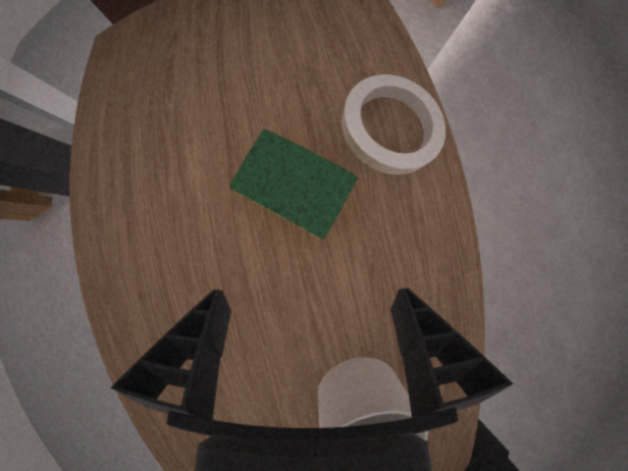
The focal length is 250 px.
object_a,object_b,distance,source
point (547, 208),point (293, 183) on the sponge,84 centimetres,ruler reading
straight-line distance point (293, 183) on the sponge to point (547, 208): 84 centimetres
